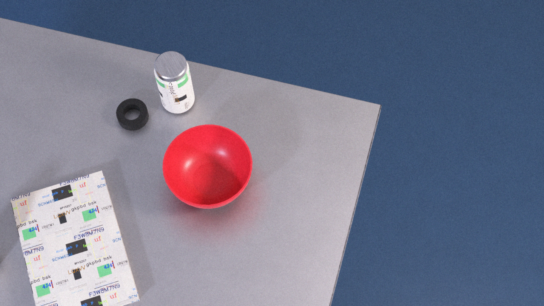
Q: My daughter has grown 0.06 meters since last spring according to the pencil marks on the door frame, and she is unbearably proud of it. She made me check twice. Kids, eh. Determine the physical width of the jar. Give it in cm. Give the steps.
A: Distance from the camera: about 177.3 cm
Opposite edges: (158, 86), (190, 78)
Size in the image = sqrt((190 - 158)^2 + (86 - 78)^2) = 33 px
Focal length: about 1000 px
True size = distance from the camera * size in the image / focal length = 177.3 * 33 / 1000 = 5.9 cm
